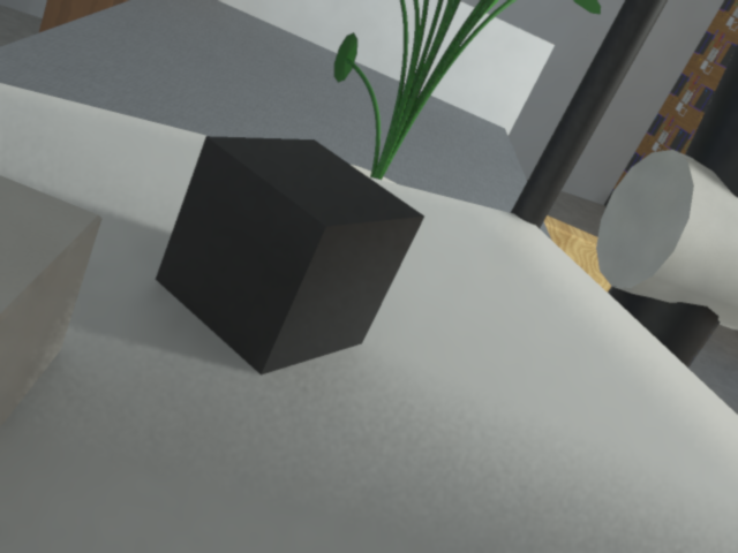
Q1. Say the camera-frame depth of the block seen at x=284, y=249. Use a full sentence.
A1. In camera coordinates, the block seen at x=284, y=249 has a depth of 21.3 cm.

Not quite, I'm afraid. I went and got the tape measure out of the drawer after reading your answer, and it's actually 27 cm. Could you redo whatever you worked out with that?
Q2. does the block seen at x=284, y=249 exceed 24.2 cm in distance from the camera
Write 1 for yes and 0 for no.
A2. 1

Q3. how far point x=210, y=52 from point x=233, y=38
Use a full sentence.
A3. From point x=210, y=52 to point x=233, y=38 it is 18.5 cm.

